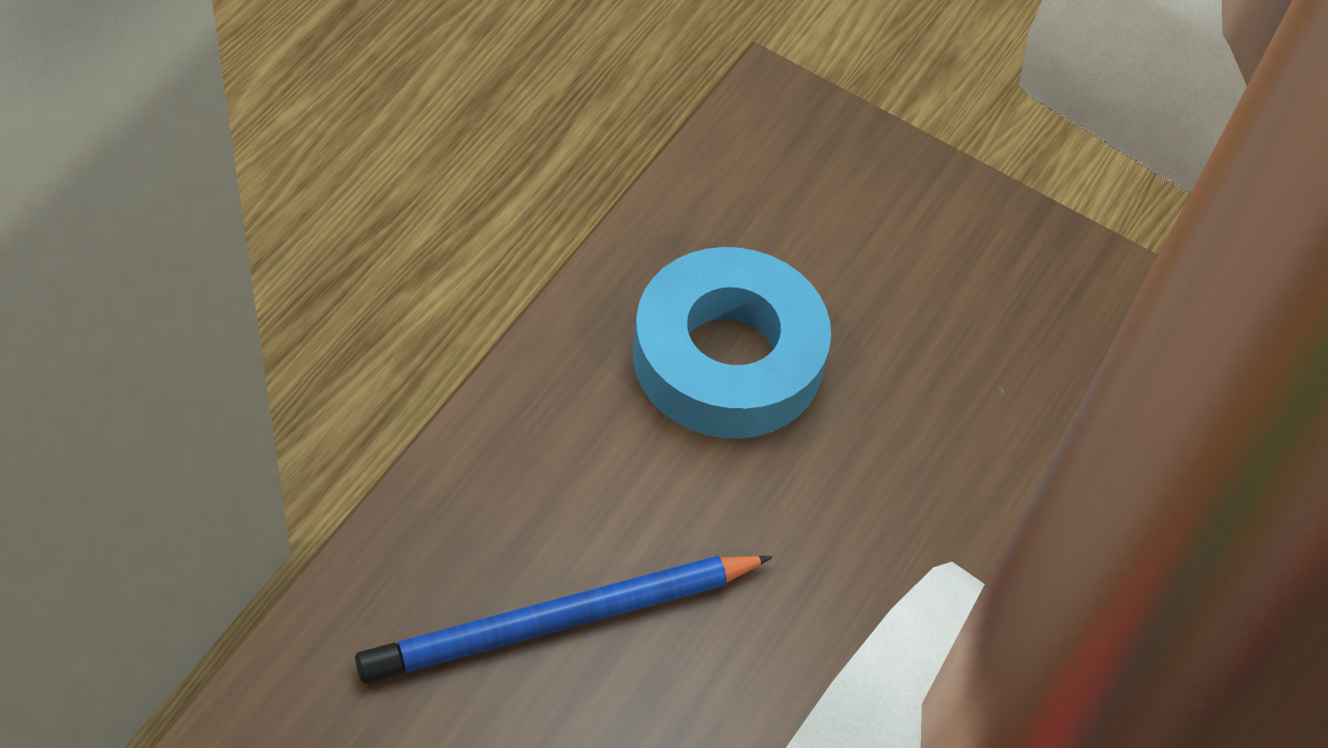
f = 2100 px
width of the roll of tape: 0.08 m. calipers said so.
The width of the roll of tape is 0.08 m.
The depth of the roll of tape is 0.86 m.
